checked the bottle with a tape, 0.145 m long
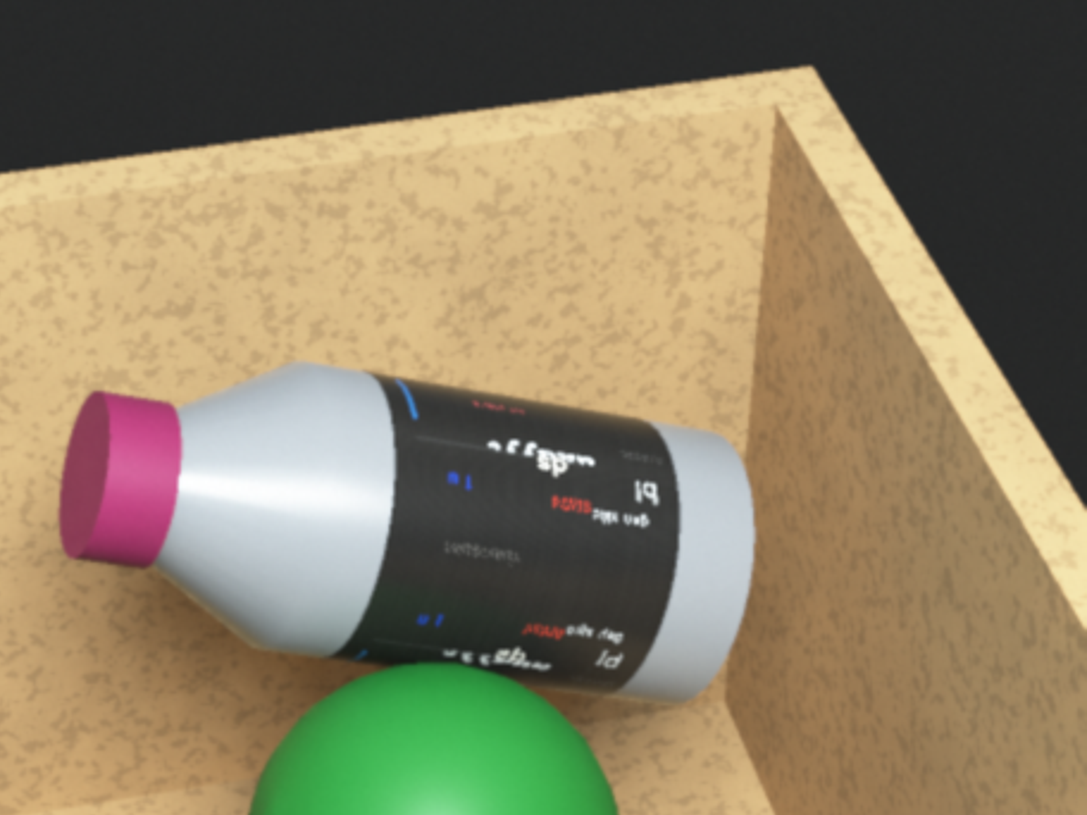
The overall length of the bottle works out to 0.145 m.
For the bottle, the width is 0.059 m.
